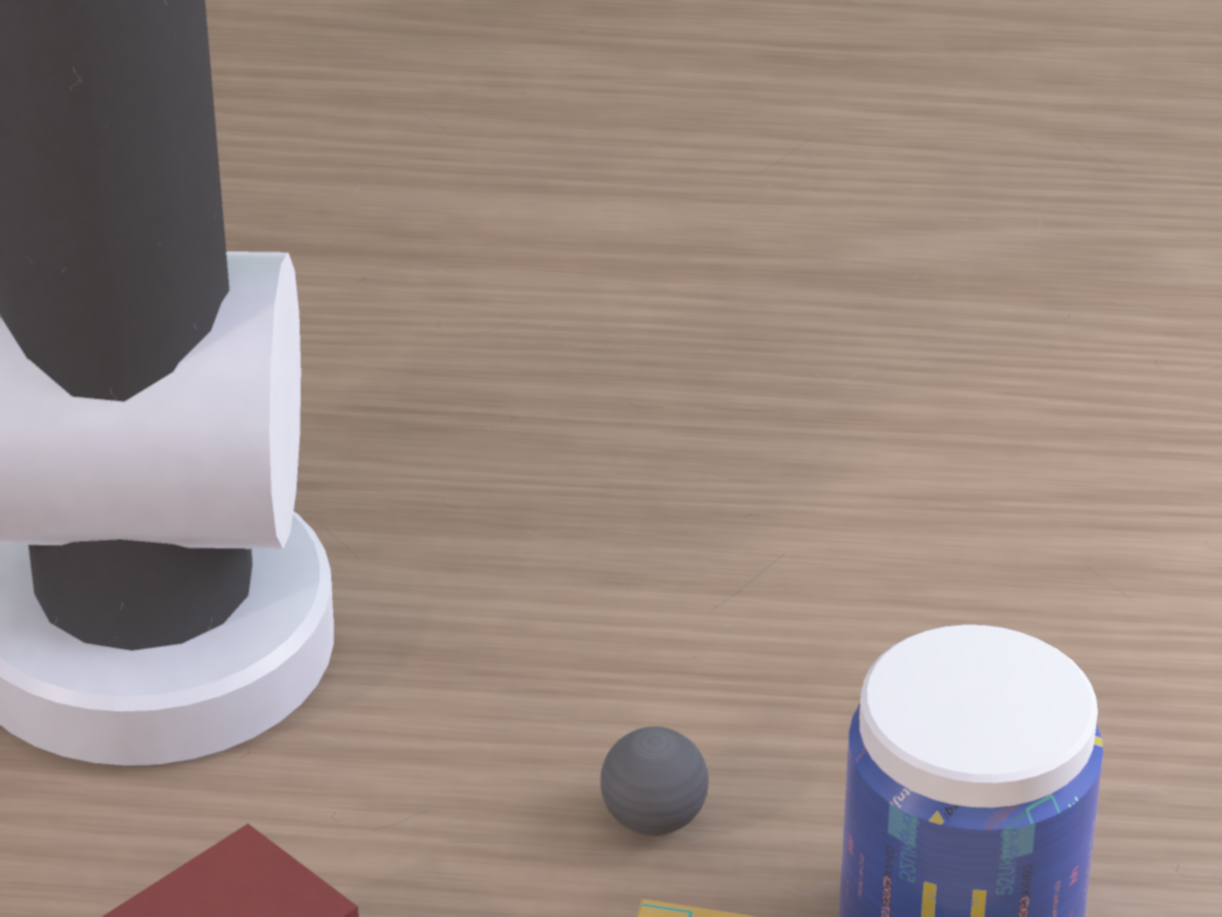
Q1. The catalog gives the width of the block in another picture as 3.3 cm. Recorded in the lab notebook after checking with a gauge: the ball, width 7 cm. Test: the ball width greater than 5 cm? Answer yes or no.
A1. yes

